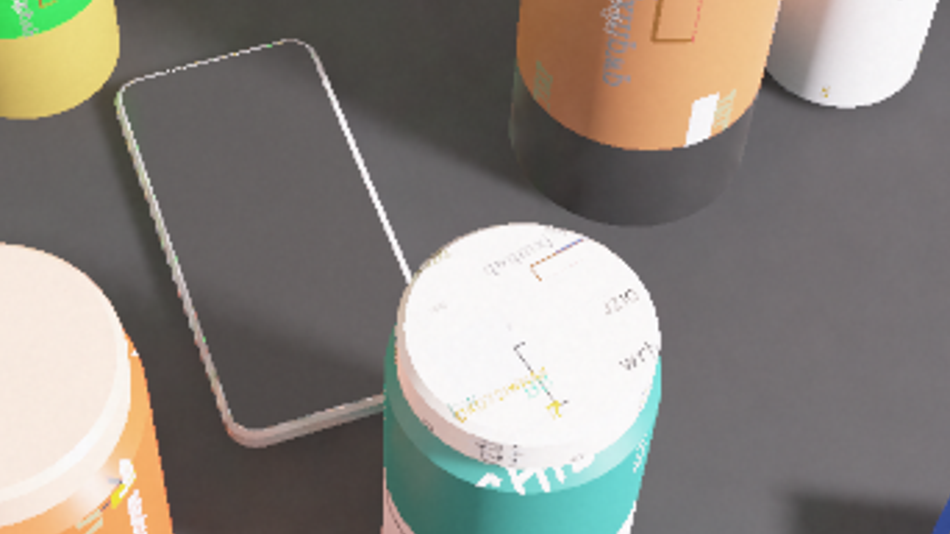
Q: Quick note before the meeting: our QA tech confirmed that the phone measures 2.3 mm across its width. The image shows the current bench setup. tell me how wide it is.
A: It looks closer to 69 mm, so I'd double-check that 2.3 mm.
